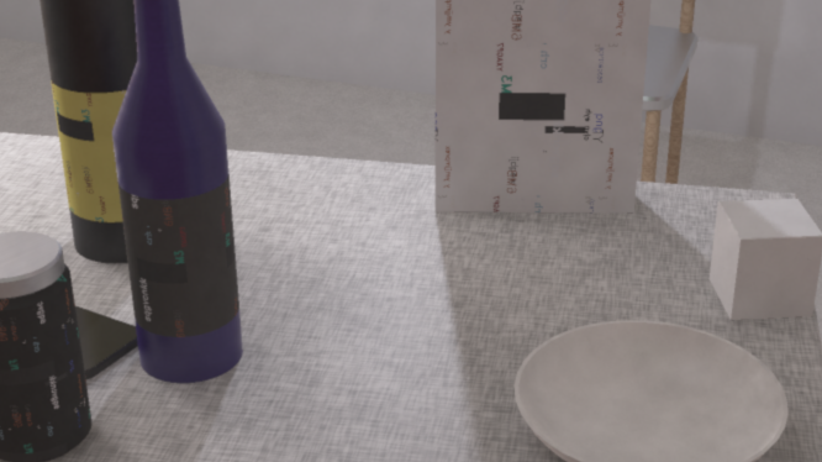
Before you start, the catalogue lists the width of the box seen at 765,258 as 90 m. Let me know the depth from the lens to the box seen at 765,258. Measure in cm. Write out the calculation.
90 m can't be right, so I'll go by the picture.
Actual size ≈ 9.0 cm
Edges: (711, 259), (820, 259)
Size in the image = 820 - 711 = 109 px
Focal length ≈ 1310 px
Depth = focal length × actual size / size in the image = 1310 × 9.0 / 109 = 108.2 cm
